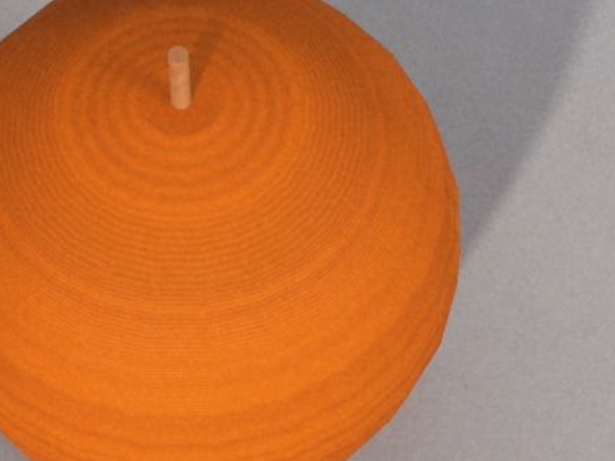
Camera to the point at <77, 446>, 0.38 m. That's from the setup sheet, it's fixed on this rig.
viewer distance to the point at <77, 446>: 0.38 m.
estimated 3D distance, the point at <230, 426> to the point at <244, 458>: 0.007 m.
